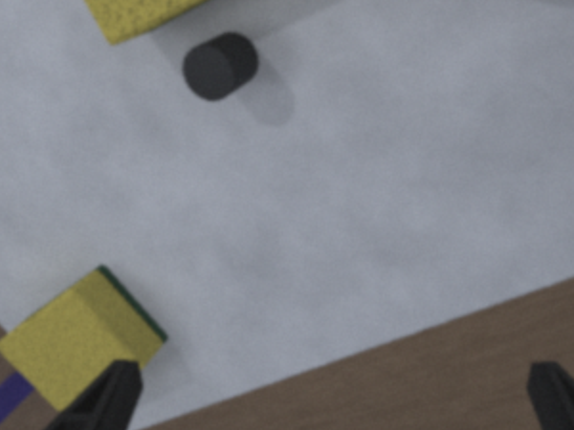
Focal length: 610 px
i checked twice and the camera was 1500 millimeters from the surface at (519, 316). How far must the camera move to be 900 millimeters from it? 600 millimeters
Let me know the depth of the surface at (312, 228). ~455 millimeters
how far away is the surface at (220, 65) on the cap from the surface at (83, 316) ~264 millimeters
